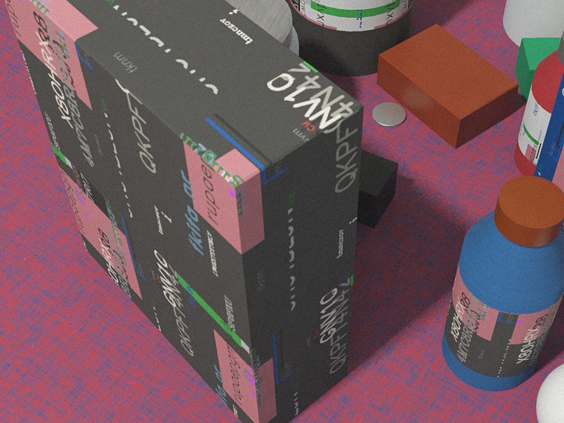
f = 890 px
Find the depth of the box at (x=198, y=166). Around 31.5 cm
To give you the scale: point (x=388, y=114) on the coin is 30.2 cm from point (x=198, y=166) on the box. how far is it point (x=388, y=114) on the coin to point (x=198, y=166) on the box 30.2 cm
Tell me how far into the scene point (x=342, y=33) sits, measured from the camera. Around 59.4 cm
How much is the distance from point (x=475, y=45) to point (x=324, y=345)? Around 30.5 cm
